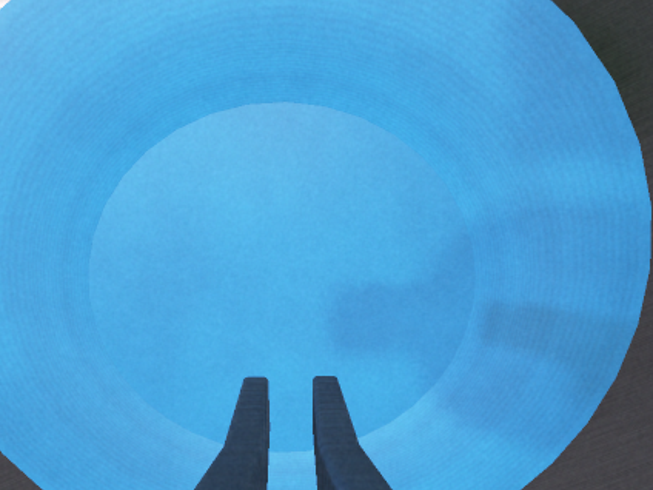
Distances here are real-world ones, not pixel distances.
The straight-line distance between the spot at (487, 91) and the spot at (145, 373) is 0.139 meters.
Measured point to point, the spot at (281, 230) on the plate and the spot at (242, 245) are 0.013 meters apart.
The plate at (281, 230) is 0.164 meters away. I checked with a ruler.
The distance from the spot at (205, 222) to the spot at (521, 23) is 0.109 meters.
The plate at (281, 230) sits 0.164 meters from the camera.
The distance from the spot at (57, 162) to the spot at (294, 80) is 0.077 meters.
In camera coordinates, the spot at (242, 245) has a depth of 0.165 meters.
